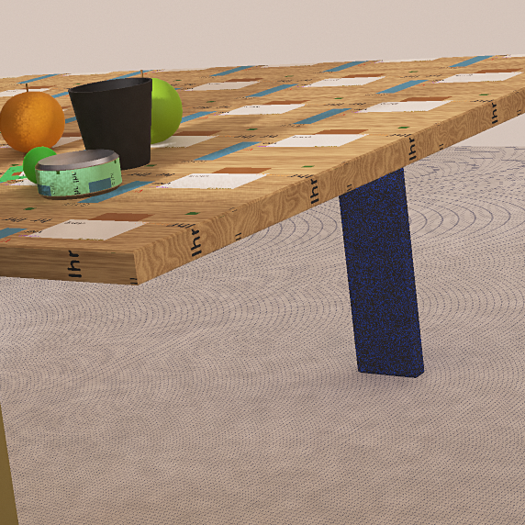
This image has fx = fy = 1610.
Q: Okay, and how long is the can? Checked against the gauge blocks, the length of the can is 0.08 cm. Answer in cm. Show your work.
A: 0.08 cm can't be right, so I'll go by the picture.
Depth ≈ 159.0 cm
Edge pixels: (37, 180), (120, 169)
Size in pixels = sqrt((120 - 37)^2 + (180 - 169)^2) = 84 px
Physical size = depth * size in pixels / focal length = 159.0 * 84 / 1610 = 8.3 cm
